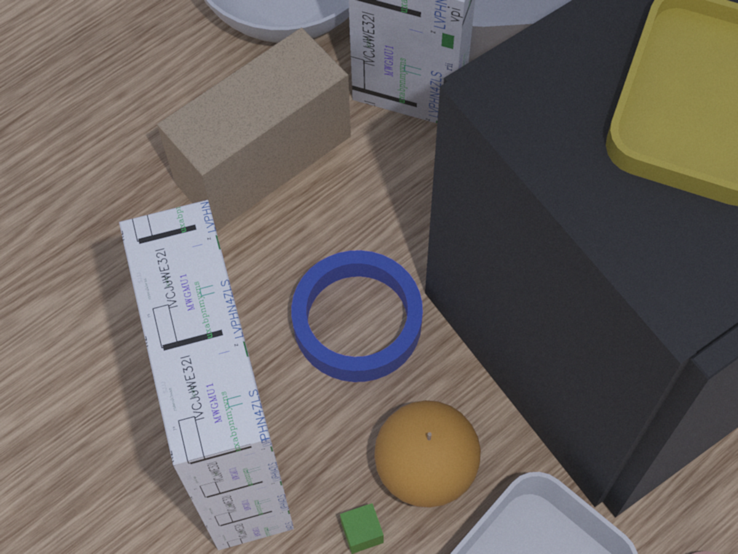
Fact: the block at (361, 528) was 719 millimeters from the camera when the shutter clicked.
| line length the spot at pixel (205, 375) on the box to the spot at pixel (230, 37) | 366 millimeters |
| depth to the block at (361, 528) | 719 millimeters |
